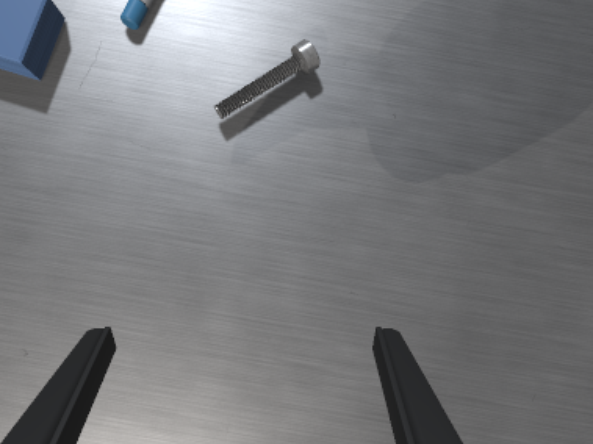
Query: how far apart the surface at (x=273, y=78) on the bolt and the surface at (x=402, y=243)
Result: 102mm.
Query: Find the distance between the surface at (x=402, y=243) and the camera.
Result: 208mm.
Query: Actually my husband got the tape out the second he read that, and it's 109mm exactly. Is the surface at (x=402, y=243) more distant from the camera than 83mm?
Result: Yes.
